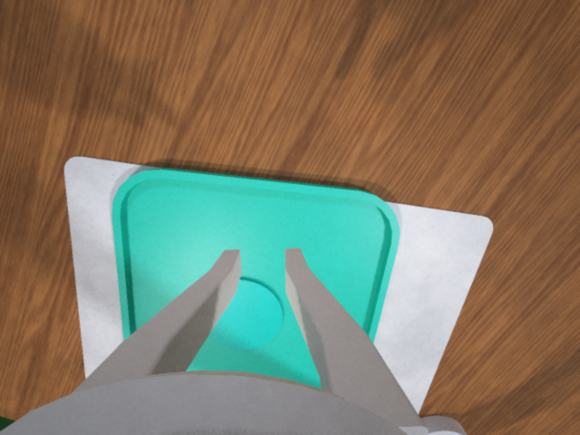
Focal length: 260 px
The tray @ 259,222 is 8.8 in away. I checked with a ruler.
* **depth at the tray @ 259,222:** 8.8 in
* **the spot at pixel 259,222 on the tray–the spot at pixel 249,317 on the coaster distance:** 3.7 in
